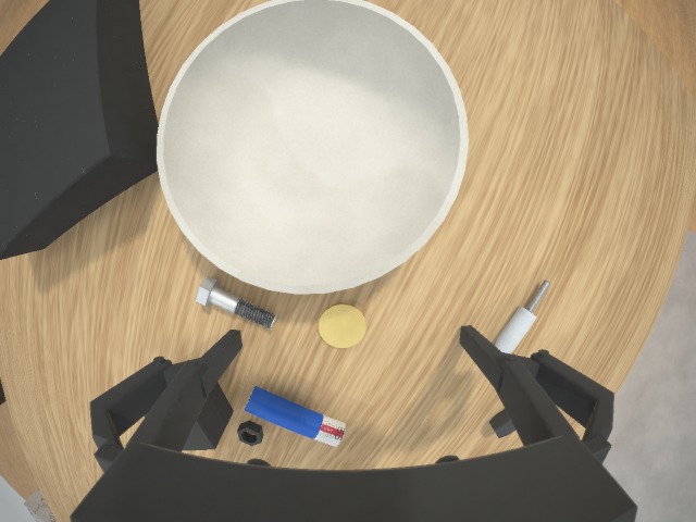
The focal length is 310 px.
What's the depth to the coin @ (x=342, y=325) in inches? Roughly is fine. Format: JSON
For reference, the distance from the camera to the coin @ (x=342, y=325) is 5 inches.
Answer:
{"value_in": 5}
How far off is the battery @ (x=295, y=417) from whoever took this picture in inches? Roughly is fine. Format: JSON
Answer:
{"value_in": 5}
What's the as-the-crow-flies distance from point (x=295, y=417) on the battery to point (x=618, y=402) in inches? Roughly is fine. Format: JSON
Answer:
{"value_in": 20}
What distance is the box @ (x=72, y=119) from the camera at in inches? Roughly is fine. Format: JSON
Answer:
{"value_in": 3}
